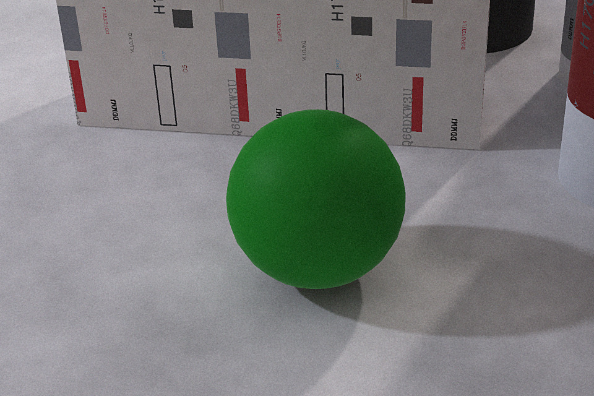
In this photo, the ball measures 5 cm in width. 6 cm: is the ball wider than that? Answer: no
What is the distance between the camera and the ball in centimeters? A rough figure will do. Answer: 27 cm
